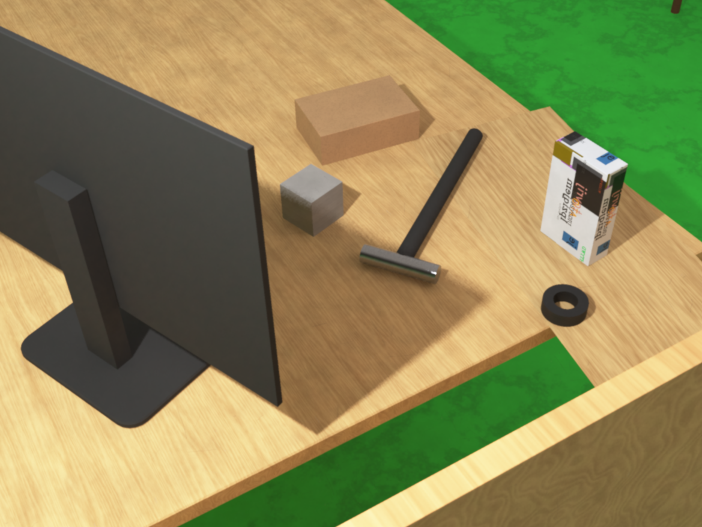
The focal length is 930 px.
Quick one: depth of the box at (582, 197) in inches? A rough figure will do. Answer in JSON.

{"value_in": 49}

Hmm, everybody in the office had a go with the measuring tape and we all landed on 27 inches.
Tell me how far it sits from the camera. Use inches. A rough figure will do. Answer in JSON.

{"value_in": 27}

